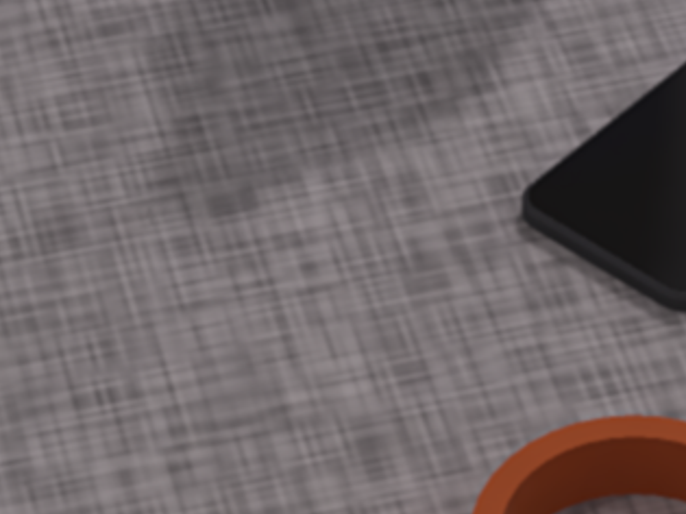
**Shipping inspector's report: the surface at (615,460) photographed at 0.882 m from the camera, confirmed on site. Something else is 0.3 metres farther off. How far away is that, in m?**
1.182 metres

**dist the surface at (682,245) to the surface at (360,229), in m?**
0.074 metres

